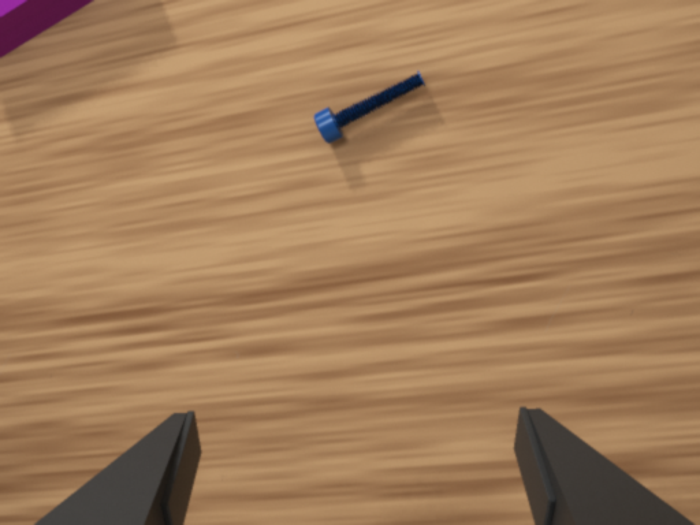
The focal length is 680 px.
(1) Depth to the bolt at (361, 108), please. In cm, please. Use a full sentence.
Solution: Along the camera's viewing axis, the bolt at (361, 108) is 30.5 cm out.
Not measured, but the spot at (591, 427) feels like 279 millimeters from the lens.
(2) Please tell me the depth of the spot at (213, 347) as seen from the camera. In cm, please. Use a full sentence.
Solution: The spot at (213, 347) is at a depth of 32.8 cm.
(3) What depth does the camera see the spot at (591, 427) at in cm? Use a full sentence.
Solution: The spot at (591, 427) sits 28.7 cm from the camera.
